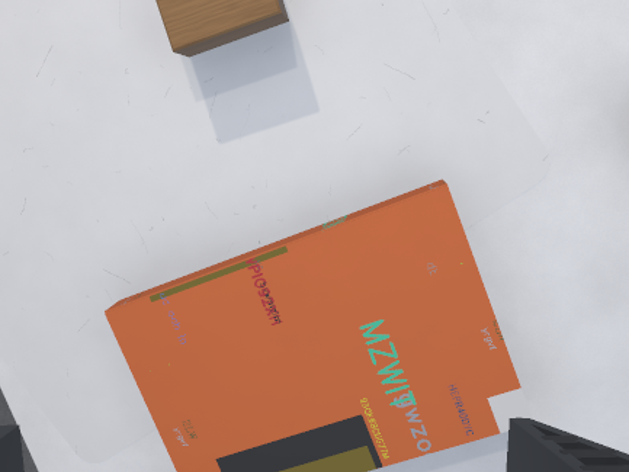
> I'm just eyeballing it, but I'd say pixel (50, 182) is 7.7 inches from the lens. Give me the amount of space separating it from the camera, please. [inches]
14.8 inches.
